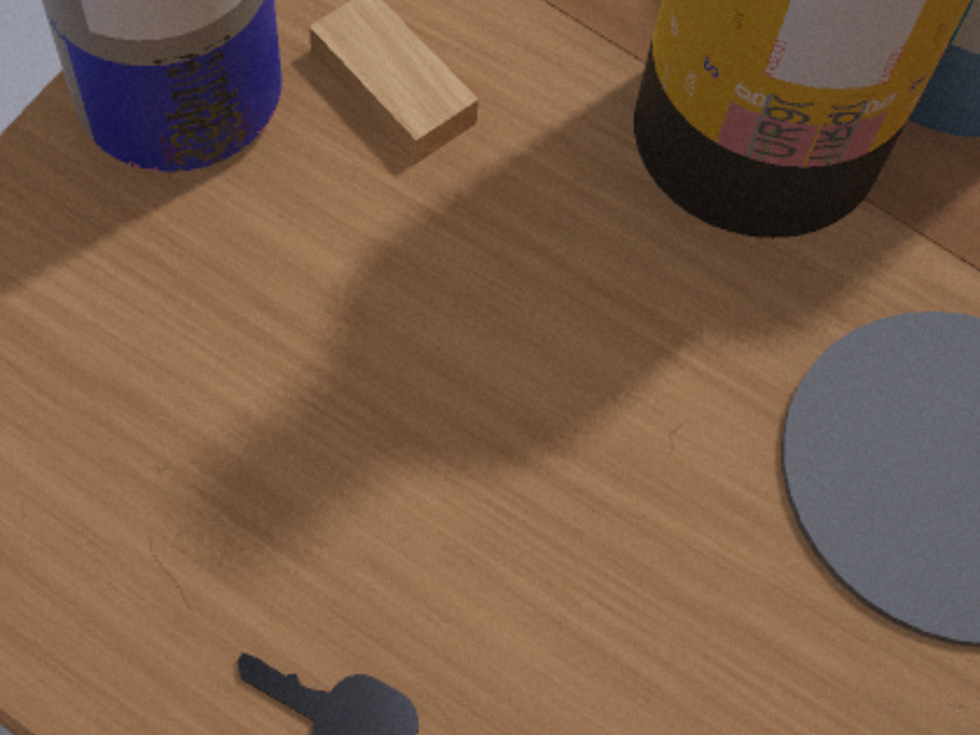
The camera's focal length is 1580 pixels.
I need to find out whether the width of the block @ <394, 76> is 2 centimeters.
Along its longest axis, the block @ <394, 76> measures 5.5 centimeters.
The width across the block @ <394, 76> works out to 2.8 centimeters.
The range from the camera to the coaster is 42.6 centimeters.
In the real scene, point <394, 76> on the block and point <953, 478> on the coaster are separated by 19.6 centimeters, point to point.
